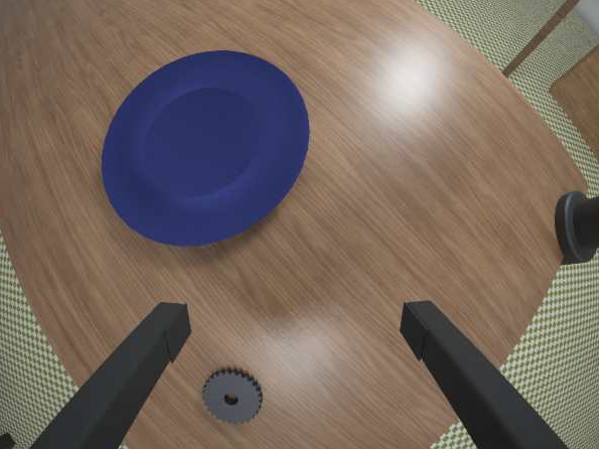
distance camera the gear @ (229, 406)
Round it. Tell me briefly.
Estimated at 0.19 metres.

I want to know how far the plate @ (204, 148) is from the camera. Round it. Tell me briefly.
About 0.24 metres from the camera.

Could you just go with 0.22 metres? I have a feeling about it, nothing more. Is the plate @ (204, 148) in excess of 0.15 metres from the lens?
Yes.

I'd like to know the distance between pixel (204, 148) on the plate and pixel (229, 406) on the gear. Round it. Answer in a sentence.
It's about 0.22 metres.

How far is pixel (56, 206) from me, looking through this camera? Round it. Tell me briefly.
0.23 metres from the camera.

